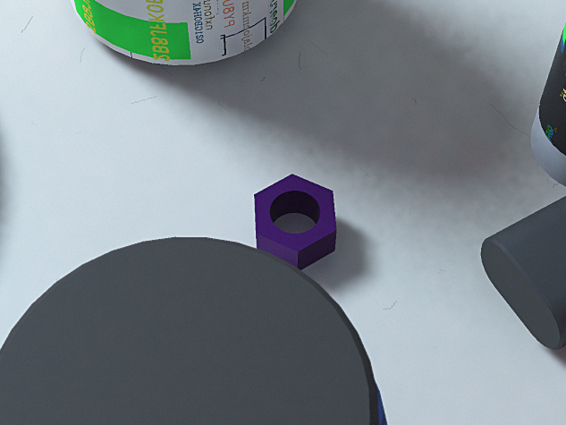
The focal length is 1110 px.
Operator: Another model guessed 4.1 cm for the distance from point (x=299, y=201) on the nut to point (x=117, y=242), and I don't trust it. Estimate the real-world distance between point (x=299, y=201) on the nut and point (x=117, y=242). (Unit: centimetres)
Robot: ~6.1 cm
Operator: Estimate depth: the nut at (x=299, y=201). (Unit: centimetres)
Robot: ~36.7 cm
